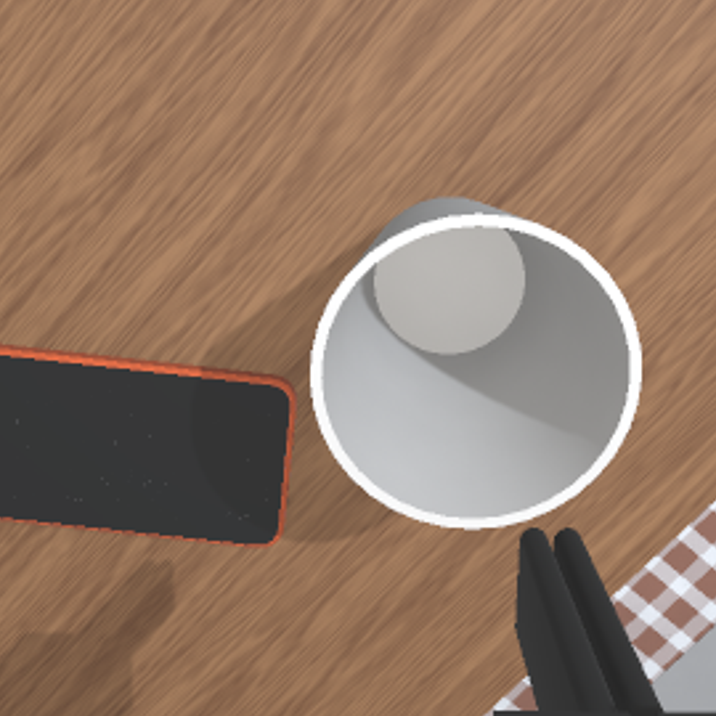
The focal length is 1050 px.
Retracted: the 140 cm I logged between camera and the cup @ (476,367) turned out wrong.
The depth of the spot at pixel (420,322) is 37.9 cm.
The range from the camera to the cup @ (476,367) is 36.8 cm.
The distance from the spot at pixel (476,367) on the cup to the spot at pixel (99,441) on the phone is 14.2 cm.
